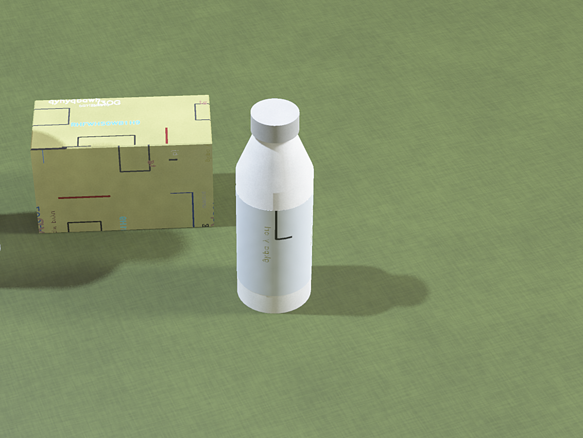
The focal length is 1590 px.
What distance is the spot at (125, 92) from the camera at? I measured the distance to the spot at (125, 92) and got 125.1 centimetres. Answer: Depth: 125.1 centimetres.
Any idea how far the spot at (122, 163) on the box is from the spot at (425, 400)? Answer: I get 26.5 centimetres.
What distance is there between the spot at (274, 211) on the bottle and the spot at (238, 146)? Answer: 21 centimetres
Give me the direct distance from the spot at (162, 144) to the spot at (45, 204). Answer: I get 9.3 centimetres.
